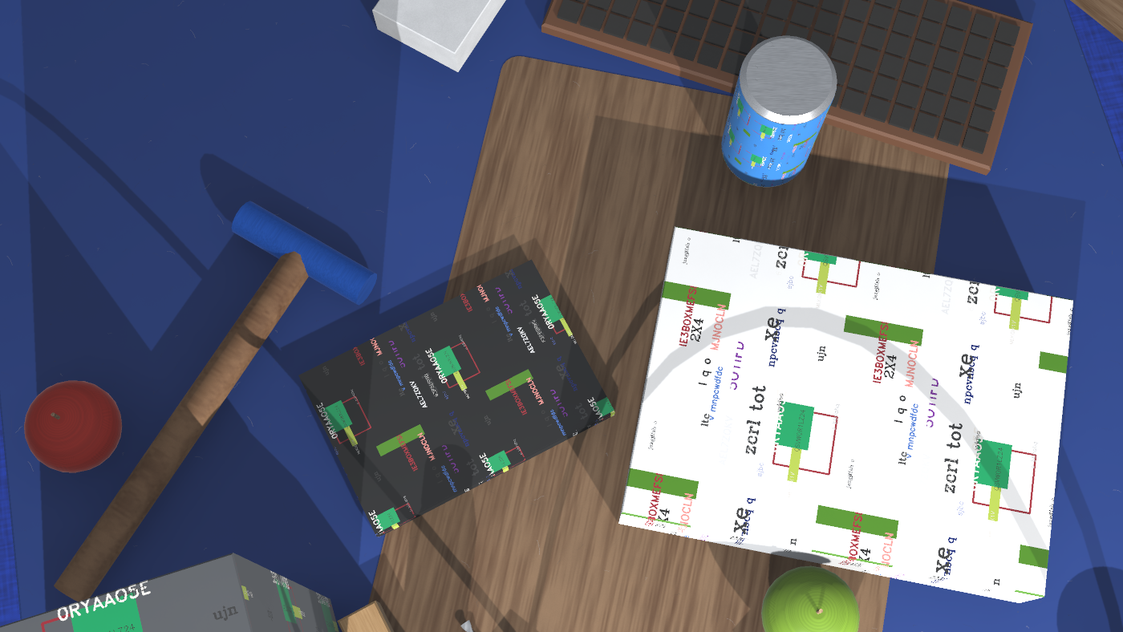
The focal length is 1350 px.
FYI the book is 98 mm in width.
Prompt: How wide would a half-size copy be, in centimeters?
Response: 4.9 centimeters.

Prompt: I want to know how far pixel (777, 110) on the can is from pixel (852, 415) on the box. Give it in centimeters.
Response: 16 centimeters.

